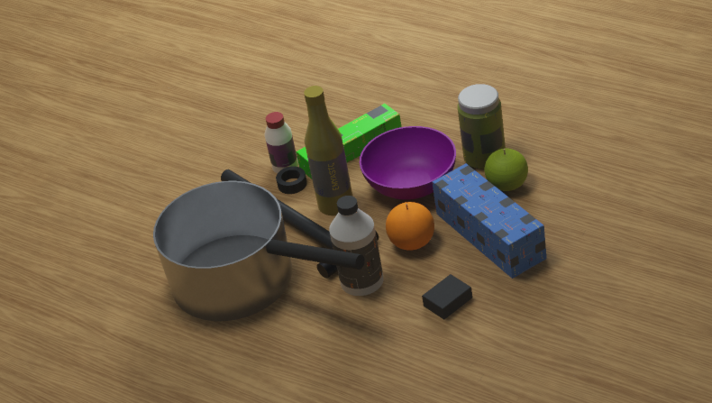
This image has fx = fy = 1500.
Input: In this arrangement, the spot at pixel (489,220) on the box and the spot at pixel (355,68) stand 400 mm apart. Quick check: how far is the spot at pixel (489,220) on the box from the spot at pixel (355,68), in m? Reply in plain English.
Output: The spot at pixel (489,220) on the box and the spot at pixel (355,68) are 0.4 m apart.
